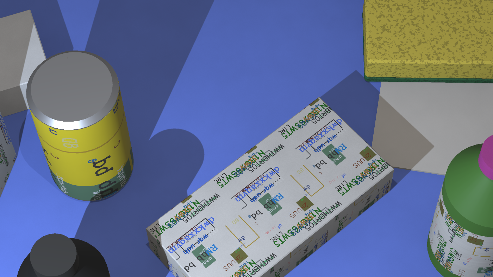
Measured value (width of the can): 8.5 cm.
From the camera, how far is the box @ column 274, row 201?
121.8 cm
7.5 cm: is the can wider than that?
yep
